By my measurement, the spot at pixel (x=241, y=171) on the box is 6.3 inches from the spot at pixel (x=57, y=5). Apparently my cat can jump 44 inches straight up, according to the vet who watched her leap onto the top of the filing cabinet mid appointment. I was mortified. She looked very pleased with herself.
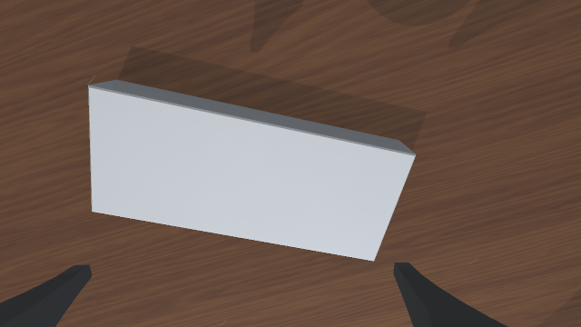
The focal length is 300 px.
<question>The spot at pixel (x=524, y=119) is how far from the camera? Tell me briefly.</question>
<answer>The camera is 8.8 inches from the spot at pixel (x=524, y=119).</answer>
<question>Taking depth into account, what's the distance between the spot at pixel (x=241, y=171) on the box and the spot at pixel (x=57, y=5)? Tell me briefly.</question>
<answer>The answer is 6.3 inches.</answer>
